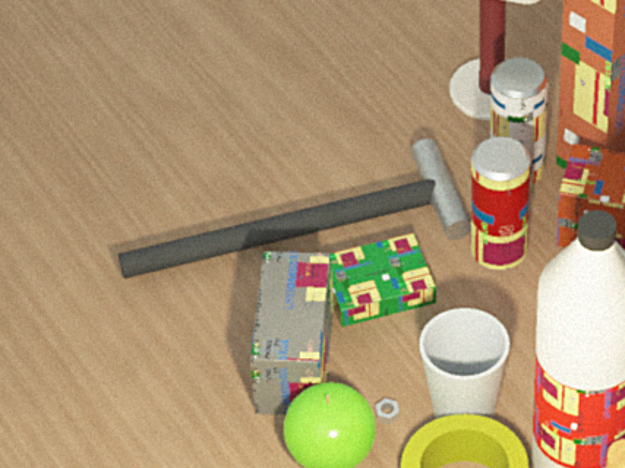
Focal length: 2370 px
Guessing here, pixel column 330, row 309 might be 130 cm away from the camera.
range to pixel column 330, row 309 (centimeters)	215
